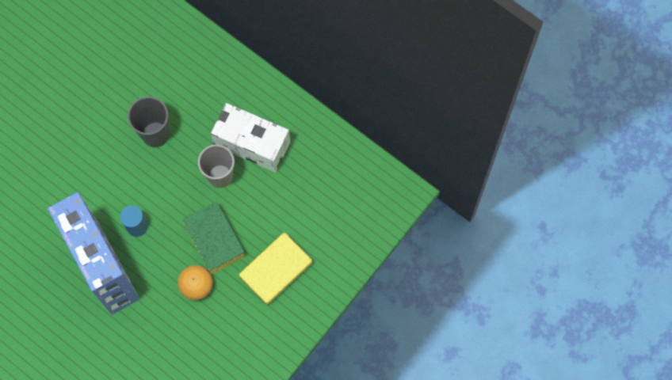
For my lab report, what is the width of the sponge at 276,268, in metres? 0.08
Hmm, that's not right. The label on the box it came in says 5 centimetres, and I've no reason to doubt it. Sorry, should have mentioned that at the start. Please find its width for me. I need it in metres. 0.05
